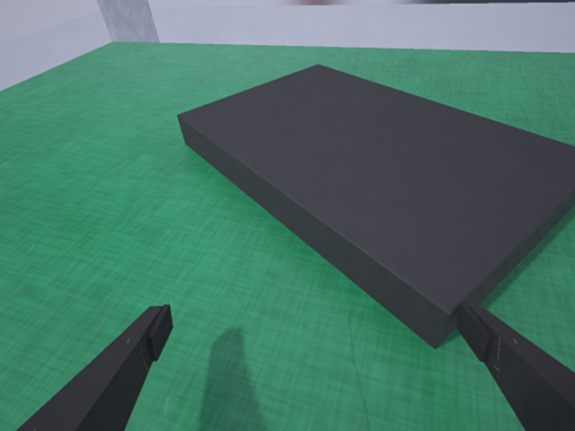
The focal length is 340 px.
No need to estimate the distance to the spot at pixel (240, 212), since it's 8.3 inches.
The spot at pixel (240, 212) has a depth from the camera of 8.3 inches.
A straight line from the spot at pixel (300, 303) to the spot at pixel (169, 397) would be 2.6 inches long.
